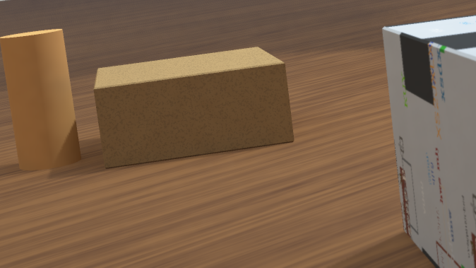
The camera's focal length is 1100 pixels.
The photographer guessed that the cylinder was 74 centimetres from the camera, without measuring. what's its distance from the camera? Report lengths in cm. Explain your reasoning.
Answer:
Physical size ≈ 3.6 cm
Edges: (10, 104), (71, 95)
Size in the image = √((71 − 10)² + (104 − 95)²) = 62 px
Distance = focal length × physical size / size in the image = 1100 × 3.6 / 62 = 63.9 cm
